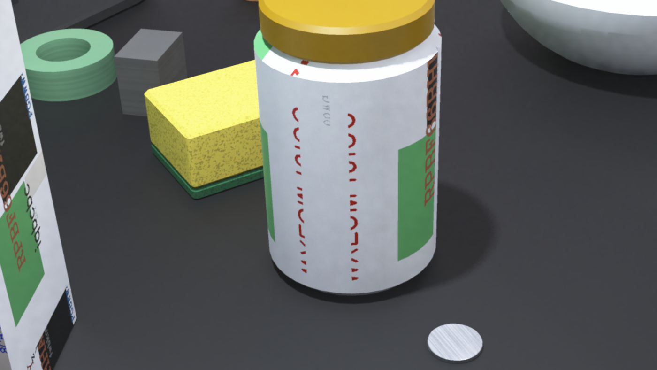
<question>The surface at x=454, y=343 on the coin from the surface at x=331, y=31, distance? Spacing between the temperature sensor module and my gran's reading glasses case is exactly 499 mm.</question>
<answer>~135 mm</answer>
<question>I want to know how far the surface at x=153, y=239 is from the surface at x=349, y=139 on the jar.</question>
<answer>~134 mm</answer>
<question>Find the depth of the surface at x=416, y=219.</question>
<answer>~447 mm</answer>
